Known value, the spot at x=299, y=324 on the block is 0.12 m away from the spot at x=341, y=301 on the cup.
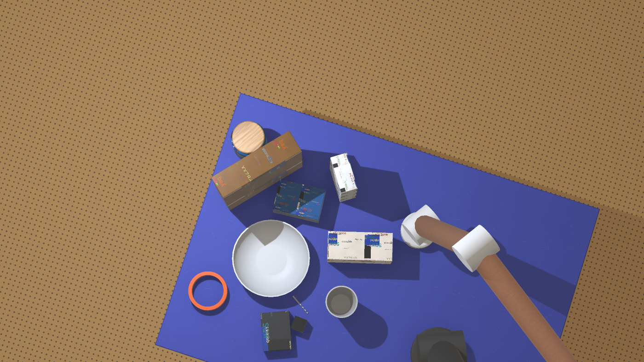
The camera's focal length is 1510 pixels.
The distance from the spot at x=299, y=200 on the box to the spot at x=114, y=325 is 0.91 m.
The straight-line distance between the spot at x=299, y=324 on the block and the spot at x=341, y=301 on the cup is 0.12 m.
